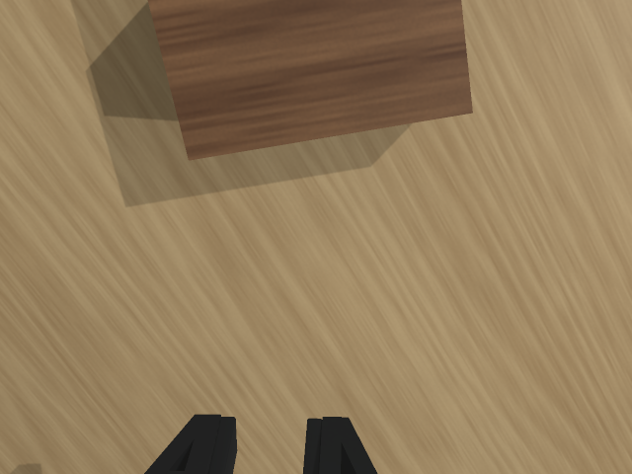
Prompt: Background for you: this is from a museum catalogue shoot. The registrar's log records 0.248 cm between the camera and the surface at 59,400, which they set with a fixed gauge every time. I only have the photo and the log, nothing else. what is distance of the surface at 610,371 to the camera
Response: 0.245 m

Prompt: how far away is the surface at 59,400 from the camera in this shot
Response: It looks closer to 0.248 m, so I'd double-check that 0.248 cm.

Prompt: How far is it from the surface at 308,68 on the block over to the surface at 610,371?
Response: 0.133 m

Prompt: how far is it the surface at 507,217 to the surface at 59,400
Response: 0.138 m

